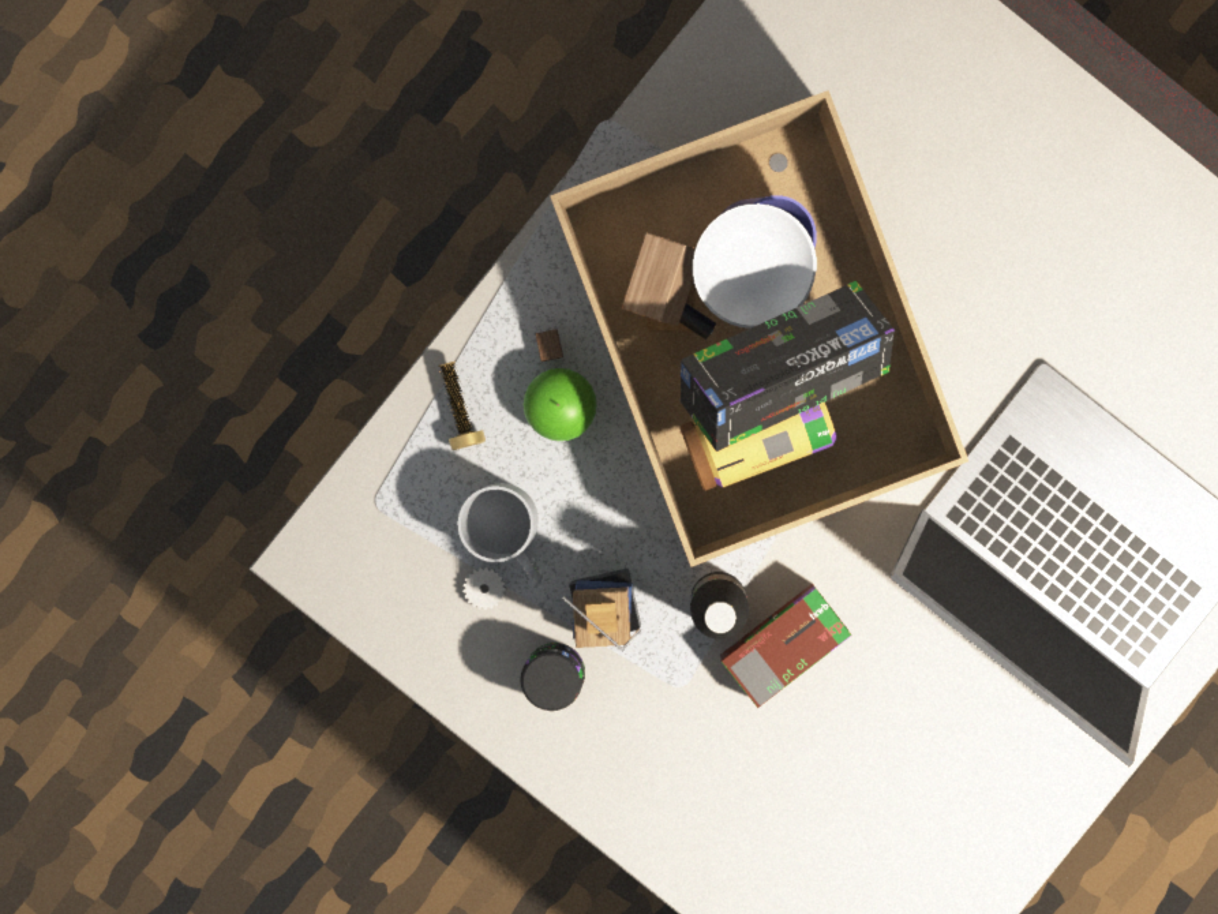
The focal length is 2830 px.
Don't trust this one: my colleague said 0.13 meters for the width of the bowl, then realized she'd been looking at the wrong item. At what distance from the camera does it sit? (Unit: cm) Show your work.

Actual span ≈ 12.5 cm
Edge pixels: (697, 288), (809, 238)
Span in pixels = sqrt((809 - 697)^2 + (288 - 238)^2) = 123 px
Distance from the camera = focal length * actual span / span in pixels = 2830 * 12.5 / 123 = 287.6 cm
